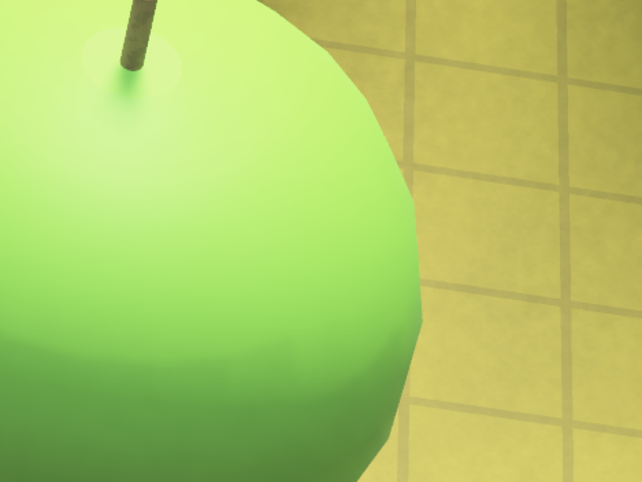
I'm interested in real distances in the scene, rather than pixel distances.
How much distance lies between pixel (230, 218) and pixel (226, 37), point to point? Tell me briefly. 2.4 centimeters
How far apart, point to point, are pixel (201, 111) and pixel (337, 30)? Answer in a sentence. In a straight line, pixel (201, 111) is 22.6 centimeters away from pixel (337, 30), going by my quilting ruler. You said it's 22.6 centimeters.
